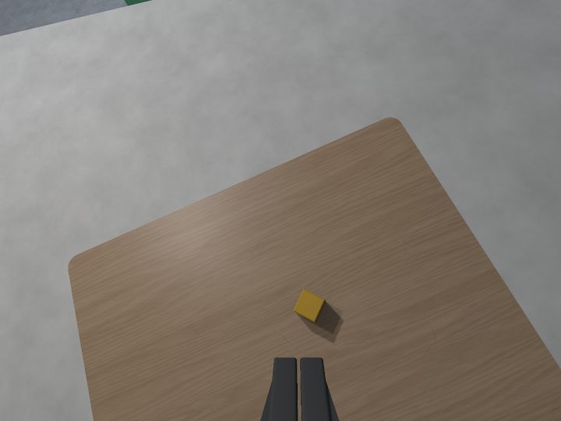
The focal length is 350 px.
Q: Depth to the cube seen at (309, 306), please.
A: 37.8 cm
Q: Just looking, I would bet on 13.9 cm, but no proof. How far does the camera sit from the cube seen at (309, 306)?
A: 37.8 cm
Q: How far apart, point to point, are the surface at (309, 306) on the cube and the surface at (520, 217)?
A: 26.1 cm
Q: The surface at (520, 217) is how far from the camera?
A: 40 cm
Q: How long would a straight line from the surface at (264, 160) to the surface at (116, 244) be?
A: 22.6 cm
